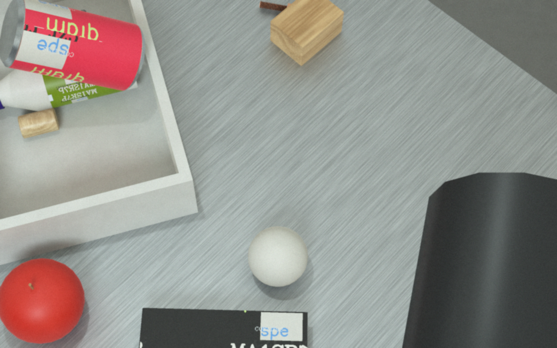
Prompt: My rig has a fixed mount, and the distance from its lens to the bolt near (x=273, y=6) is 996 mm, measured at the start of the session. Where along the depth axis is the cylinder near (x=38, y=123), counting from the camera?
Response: 909 mm

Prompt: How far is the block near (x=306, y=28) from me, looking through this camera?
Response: 951 mm

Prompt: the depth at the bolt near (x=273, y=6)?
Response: 996 mm

